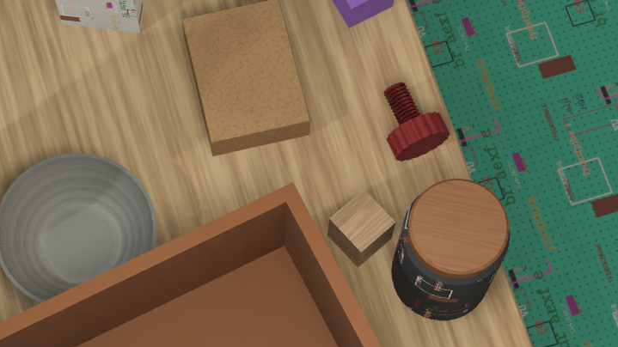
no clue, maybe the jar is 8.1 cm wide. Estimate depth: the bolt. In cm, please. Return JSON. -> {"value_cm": 130.2}
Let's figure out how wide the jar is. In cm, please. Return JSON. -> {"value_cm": 7.5}
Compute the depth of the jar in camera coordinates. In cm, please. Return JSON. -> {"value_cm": 117.7}
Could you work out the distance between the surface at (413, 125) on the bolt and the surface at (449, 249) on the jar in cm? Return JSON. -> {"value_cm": 15.7}
